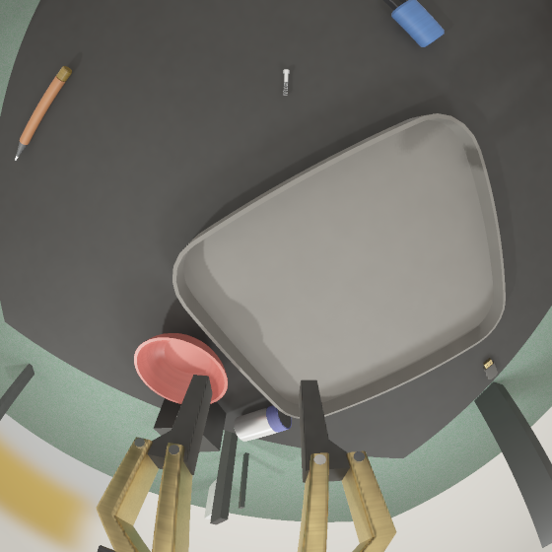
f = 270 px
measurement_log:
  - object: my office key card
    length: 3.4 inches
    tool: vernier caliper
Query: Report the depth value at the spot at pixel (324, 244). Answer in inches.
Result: 8.1 inches.
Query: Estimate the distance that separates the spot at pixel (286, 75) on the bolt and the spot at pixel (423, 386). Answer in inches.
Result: 14 inches.
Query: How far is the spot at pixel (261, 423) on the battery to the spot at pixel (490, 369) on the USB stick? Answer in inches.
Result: 12.1 inches.
